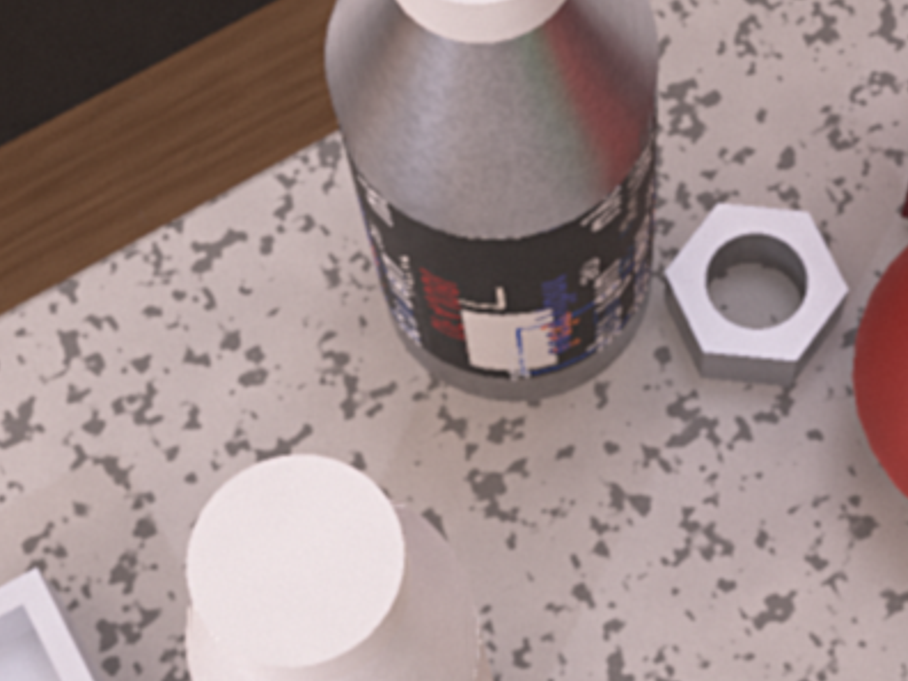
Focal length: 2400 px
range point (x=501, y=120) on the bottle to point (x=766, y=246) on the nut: 4.8 in
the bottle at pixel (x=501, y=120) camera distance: 15 in
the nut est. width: 1.4 in
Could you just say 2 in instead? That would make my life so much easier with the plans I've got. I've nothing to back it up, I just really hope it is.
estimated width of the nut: 1.4 in
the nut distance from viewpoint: 19.4 in
